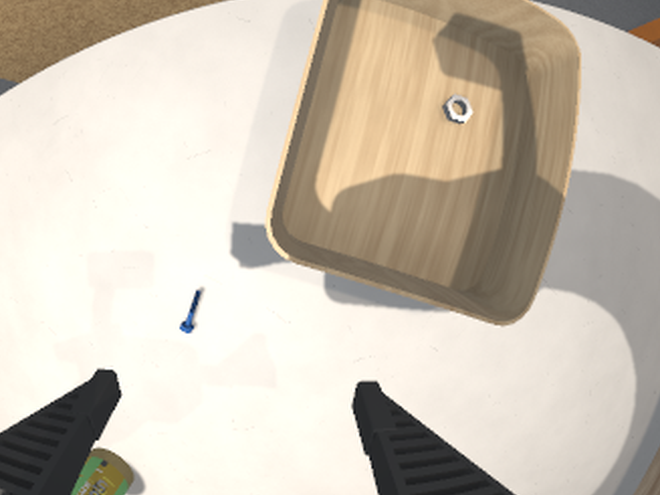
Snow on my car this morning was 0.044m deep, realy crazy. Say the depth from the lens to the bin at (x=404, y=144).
about 0.204m

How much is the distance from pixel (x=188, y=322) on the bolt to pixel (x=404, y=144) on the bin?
about 0.182m

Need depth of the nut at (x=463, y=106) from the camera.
about 0.198m

